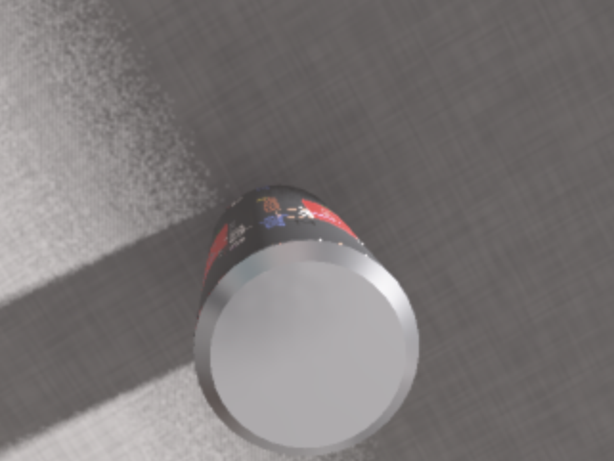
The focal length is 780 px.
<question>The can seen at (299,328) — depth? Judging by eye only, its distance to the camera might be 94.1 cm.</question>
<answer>The can seen at (299,328) sits about 17.7 cm away.</answer>
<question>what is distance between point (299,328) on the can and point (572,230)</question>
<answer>About 17.9 cm apart.</answer>
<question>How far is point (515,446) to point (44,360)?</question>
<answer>About 20 cm.</answer>
